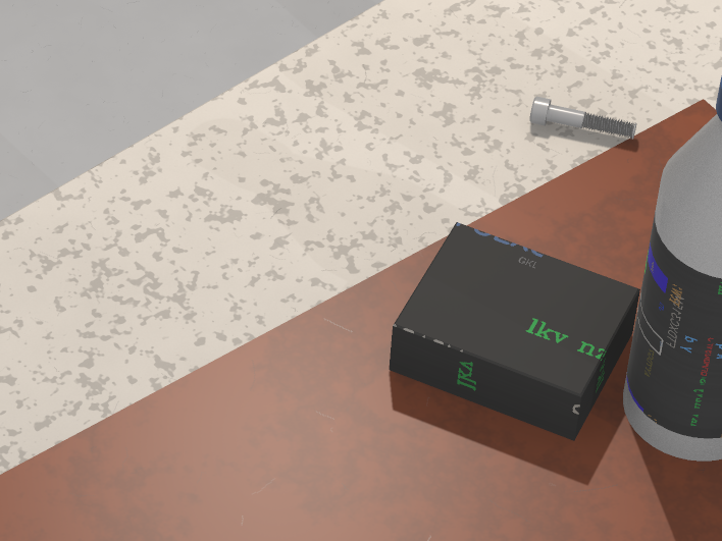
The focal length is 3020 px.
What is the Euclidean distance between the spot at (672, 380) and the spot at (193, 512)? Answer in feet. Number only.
0.7
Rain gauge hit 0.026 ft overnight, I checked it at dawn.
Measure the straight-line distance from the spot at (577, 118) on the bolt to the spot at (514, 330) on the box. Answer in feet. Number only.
0.5
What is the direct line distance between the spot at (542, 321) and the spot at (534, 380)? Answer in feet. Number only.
0.1
